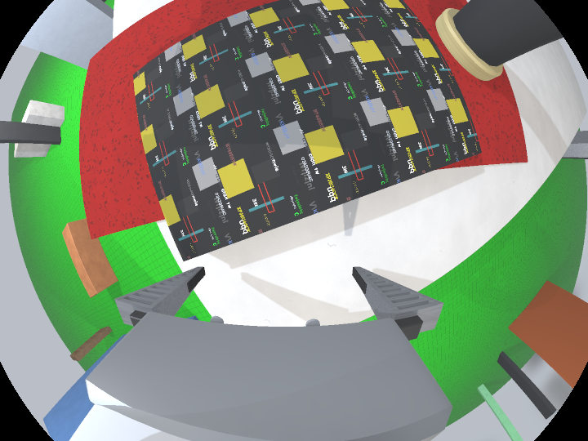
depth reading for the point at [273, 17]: 9 cm
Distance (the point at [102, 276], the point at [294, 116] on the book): 139 cm
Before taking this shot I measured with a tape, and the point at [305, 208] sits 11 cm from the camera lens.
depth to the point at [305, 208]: 11 cm
